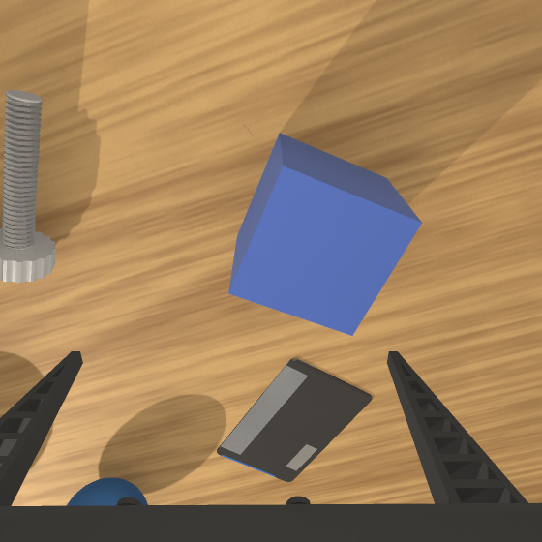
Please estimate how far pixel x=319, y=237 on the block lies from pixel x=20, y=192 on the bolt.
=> 0.115 meters
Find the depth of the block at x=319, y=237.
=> 0.147 meters
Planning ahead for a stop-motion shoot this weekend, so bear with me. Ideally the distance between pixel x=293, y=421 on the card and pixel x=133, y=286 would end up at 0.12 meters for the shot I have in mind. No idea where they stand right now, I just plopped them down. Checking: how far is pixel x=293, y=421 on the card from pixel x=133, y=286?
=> 0.119 meters
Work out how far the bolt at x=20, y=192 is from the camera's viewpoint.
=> 0.17 meters
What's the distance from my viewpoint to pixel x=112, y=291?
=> 0.214 meters
